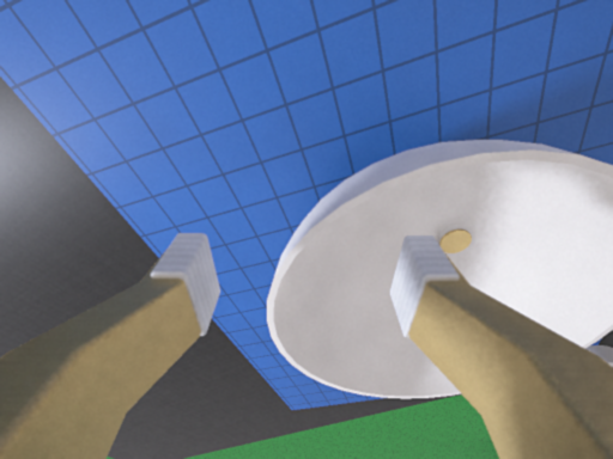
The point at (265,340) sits 260 mm from the camera.
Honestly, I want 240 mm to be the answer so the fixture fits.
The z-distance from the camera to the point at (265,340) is 260 mm.
